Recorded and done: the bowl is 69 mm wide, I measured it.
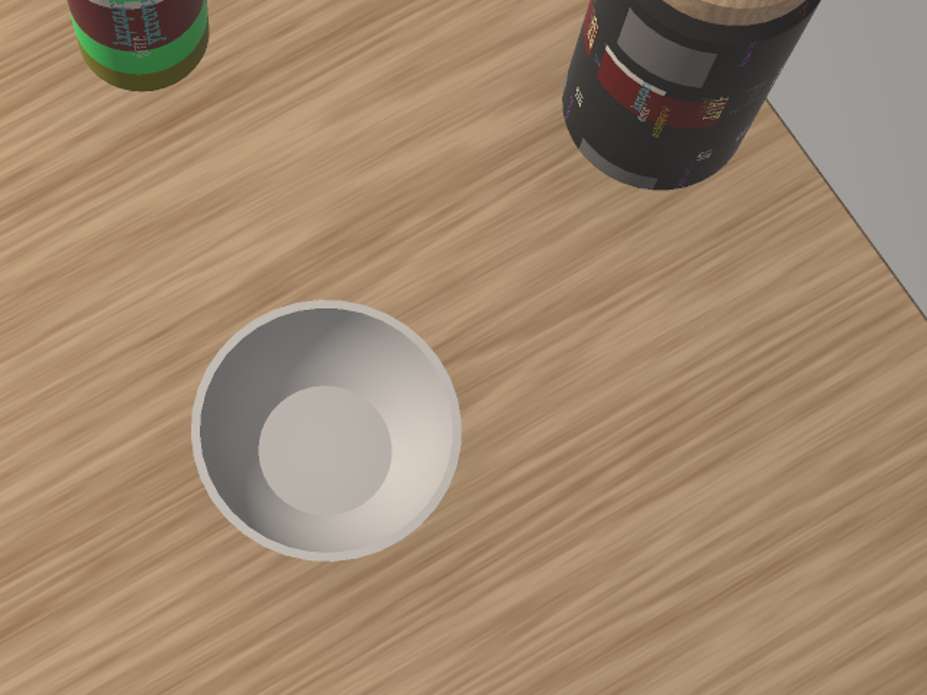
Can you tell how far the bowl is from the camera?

489 mm

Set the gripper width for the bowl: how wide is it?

69 mm

